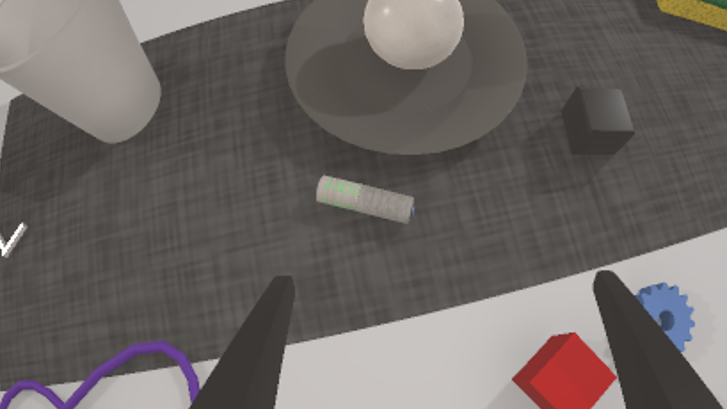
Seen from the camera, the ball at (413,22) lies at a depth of 218 mm.
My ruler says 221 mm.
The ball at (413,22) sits 221 mm from the camera.
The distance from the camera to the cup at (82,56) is 190 mm.
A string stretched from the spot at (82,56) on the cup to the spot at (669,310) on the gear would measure 335 mm.
